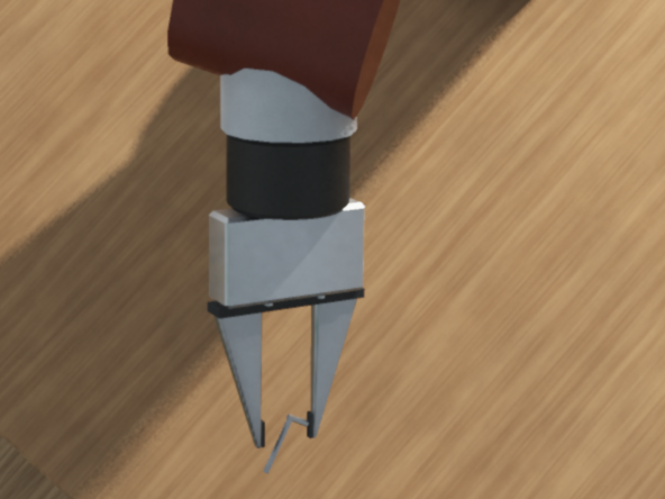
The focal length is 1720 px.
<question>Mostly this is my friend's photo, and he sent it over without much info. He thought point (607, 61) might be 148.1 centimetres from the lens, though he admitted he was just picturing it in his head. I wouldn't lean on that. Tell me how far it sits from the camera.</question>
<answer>134.4 centimetres</answer>
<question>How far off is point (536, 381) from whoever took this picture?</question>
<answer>128.3 centimetres</answer>
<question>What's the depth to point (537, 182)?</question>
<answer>132 centimetres</answer>
